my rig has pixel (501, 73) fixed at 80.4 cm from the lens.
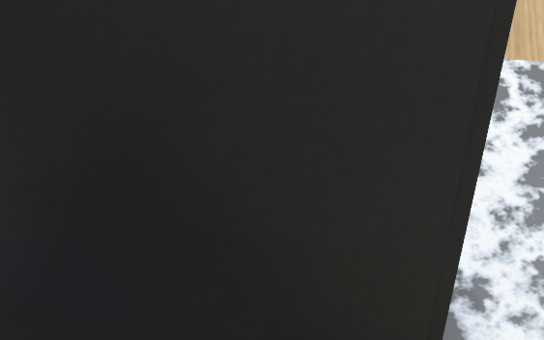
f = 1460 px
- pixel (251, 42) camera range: 45 cm
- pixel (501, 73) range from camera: 80.4 cm
